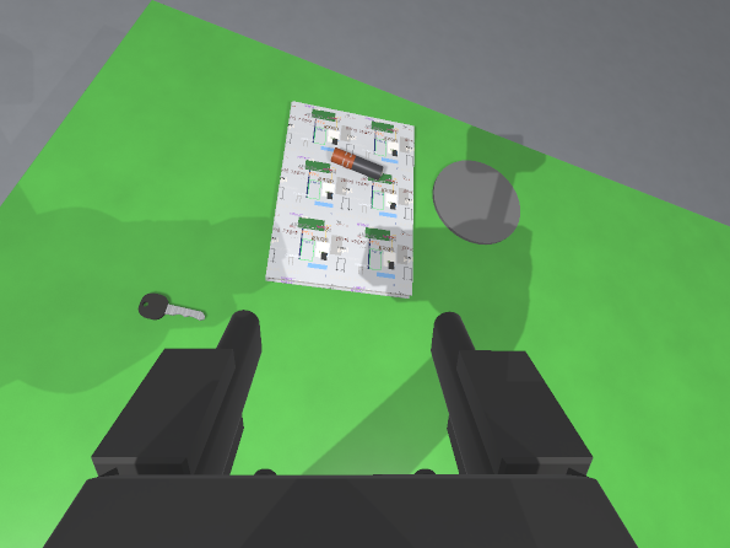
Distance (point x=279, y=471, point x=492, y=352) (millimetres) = 237
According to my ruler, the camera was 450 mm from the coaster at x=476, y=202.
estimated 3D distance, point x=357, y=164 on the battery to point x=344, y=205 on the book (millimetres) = 45
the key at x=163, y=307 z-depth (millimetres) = 337
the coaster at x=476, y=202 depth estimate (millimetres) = 450
